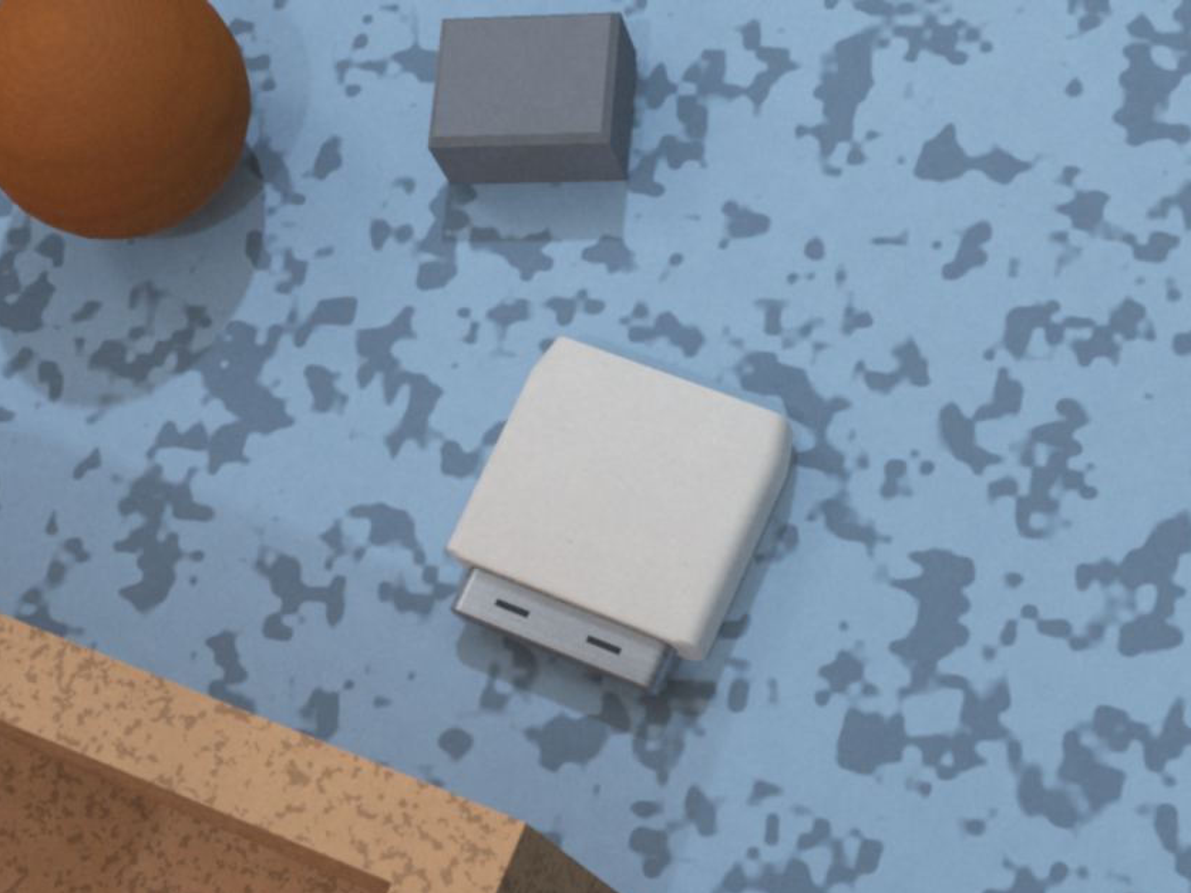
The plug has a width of 0.041m.
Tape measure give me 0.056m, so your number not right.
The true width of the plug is 0.056m.
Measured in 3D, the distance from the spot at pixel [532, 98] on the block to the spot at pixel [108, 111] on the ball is 0.085m.
